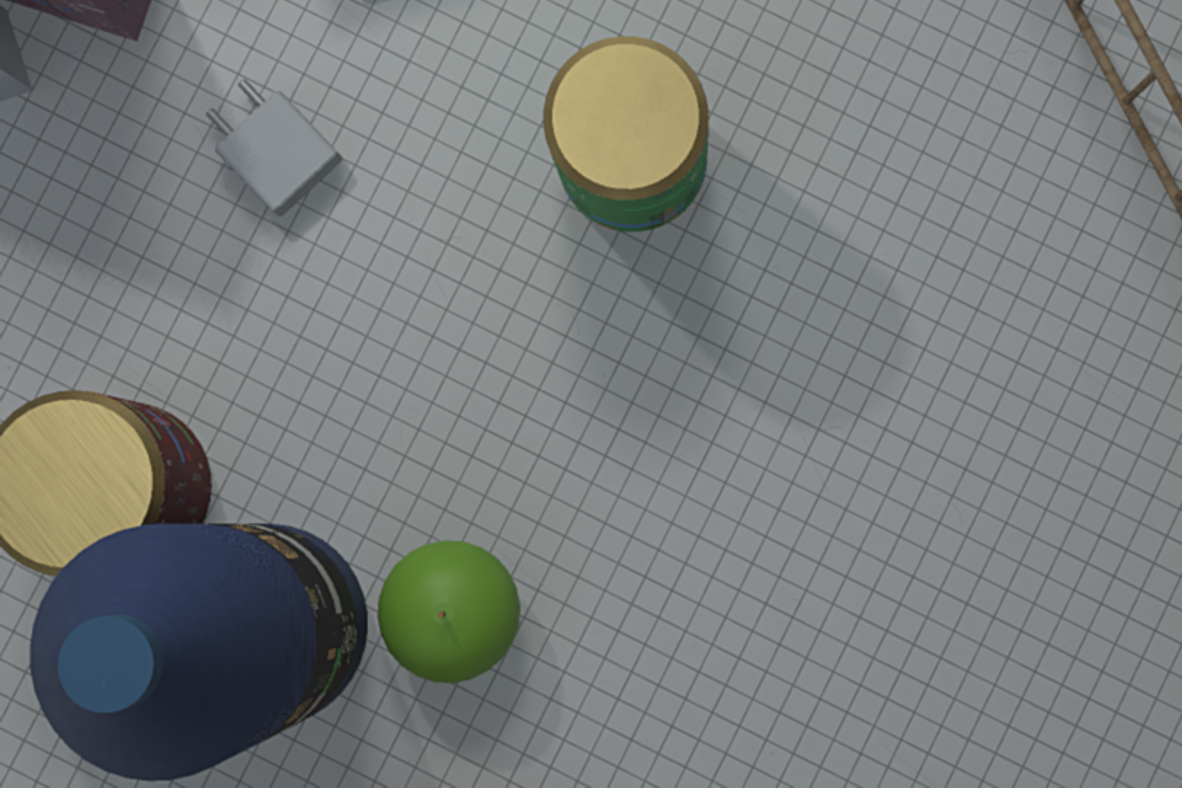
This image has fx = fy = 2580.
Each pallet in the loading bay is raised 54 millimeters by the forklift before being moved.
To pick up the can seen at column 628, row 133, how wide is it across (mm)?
64 millimeters
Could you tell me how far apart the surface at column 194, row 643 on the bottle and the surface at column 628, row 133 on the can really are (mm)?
282 millimeters
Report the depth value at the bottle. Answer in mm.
849 millimeters
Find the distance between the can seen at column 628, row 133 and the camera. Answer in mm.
1021 millimeters
